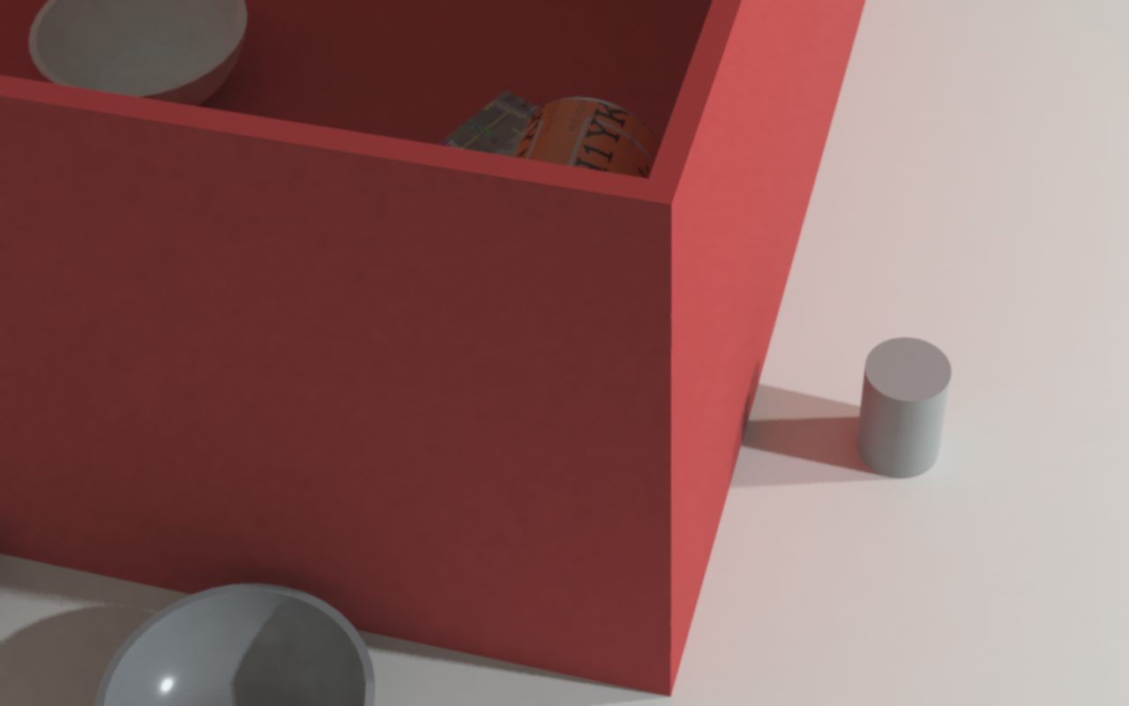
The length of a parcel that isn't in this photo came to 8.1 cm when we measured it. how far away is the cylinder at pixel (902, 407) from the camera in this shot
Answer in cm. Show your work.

Real size ≈ 5.0 cm
Endpoints: (891, 476), (912, 338)
Apparent size = √((912 - 891)² + (476 - 338)²) = 140 px
Focal length ≈ 2030 px
Depth = focal length · real size / apparent size = 2030 · 5.0 / 140 = 72.5 cm
